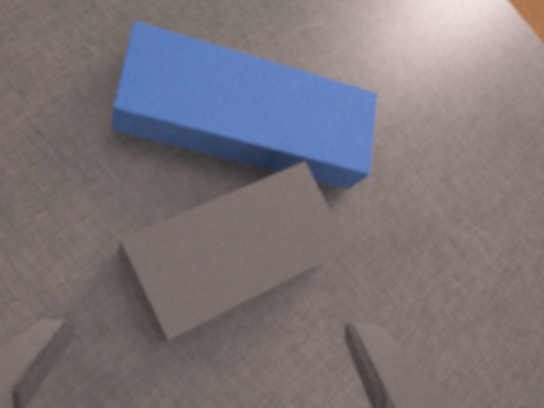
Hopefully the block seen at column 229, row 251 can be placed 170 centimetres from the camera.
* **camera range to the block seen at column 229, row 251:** 27.9 centimetres
